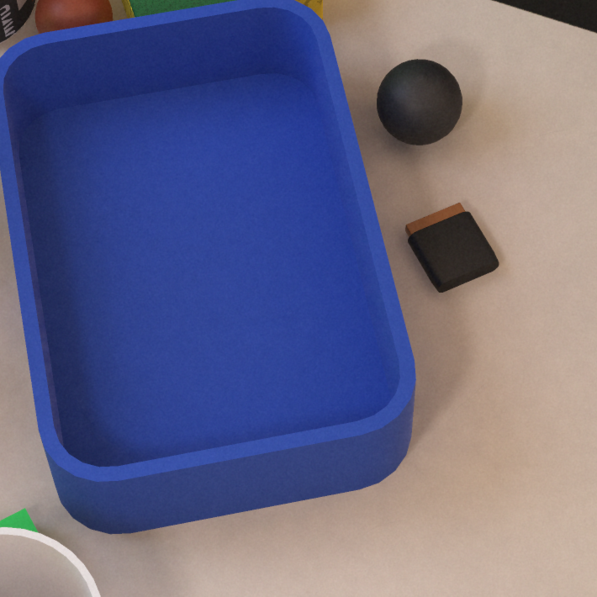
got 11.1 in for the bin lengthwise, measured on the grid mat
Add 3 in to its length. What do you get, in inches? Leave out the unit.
14.1
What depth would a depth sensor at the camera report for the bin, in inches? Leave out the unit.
42.4
